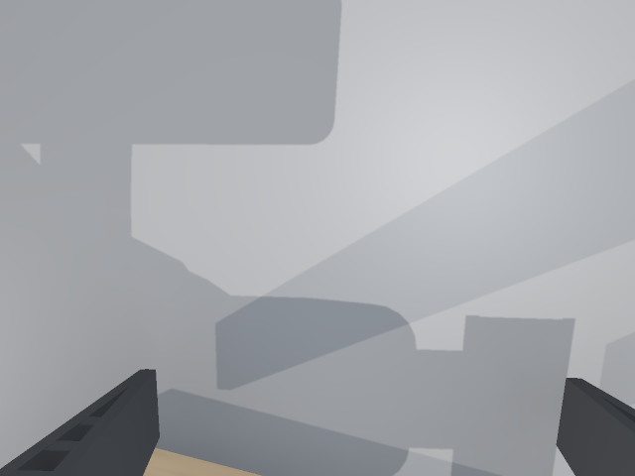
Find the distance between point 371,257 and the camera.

108 millimeters

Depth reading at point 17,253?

110 millimeters

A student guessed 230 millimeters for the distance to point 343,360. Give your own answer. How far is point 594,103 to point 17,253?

127 millimeters

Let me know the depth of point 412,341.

112 millimeters

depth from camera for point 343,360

114 millimeters

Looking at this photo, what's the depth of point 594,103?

99 millimeters

